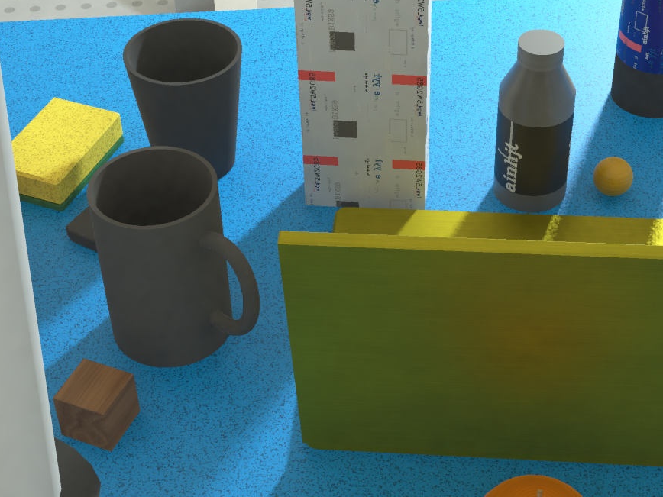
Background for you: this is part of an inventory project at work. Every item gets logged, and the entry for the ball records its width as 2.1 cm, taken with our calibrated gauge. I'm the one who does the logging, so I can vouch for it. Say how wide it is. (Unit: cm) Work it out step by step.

Actual span = 2.1 cm, as given
There's nothing to calculate: the width is 2.1 cm.
